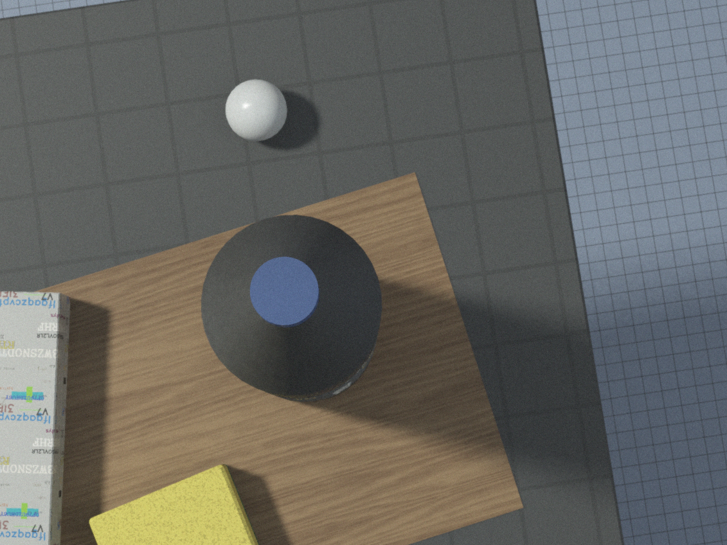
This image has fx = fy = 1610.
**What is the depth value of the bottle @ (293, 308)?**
701mm

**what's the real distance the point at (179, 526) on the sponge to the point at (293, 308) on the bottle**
311mm

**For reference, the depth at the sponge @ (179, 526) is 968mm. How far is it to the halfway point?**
484mm

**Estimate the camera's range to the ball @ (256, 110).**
987mm

